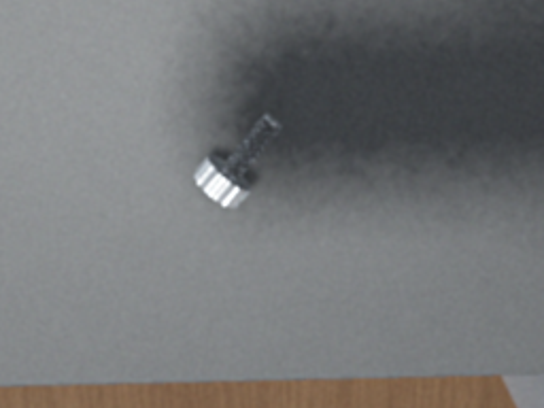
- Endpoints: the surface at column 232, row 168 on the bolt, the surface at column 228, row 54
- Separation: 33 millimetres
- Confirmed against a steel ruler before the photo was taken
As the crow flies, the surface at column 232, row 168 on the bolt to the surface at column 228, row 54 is 33 millimetres.
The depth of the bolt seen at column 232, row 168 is 248 millimetres.
